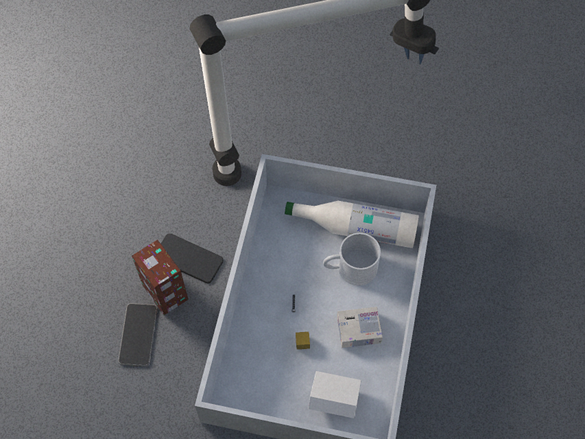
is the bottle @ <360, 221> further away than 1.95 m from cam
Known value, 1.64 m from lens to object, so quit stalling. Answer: No.
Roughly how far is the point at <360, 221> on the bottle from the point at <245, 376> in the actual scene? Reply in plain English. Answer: As the crow flies, the point at <360, 221> on the bottle to the point at <245, 376> is 0.34 m.
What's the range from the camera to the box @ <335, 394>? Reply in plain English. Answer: The camera sees the box @ <335, 394> at a depth of 1.5 m.
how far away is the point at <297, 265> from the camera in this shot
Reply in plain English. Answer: The distance between the lens and the point at <297, 265> is 1.66 m.
